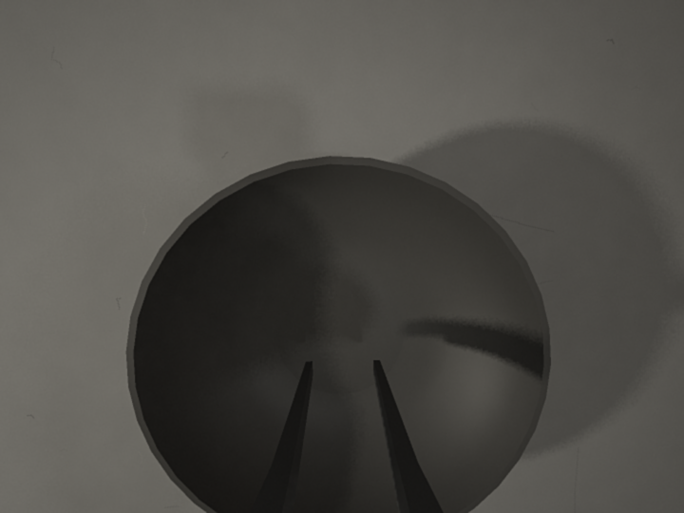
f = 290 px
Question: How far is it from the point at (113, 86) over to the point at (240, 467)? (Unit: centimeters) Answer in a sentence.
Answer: Between the point at (113, 86) and the point at (240, 467), the distance is 20.7 centimeters.

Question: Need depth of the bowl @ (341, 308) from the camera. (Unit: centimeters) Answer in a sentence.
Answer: In camera coordinates, the bowl @ (341, 308) has a depth of 16.4 centimeters.

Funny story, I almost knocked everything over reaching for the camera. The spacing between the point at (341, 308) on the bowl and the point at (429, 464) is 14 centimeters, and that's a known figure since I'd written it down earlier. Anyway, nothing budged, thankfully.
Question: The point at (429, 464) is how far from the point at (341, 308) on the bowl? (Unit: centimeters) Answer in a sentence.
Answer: Measured point to point, the point at (341, 308) on the bowl and the point at (429, 464) are 14 centimeters apart.

